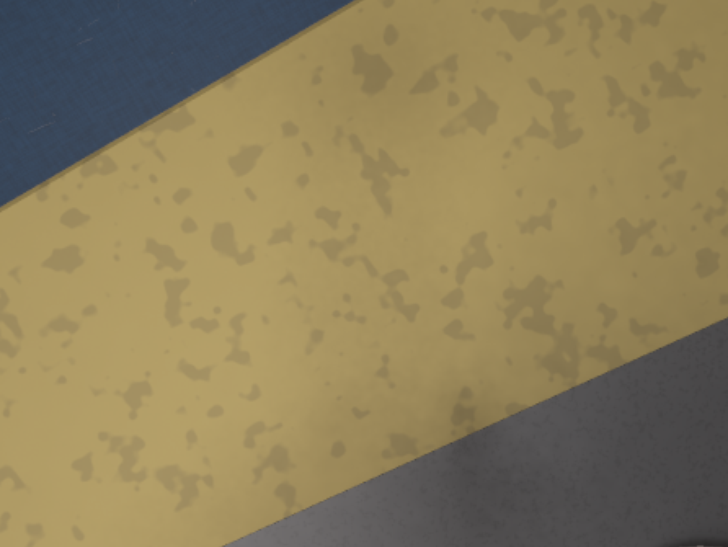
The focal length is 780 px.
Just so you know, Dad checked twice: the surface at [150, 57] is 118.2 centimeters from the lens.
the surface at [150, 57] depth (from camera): 118.2 centimeters
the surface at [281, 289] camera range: 28 centimeters
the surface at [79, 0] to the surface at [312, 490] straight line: 108 centimeters
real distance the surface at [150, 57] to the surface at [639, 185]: 102.2 centimeters
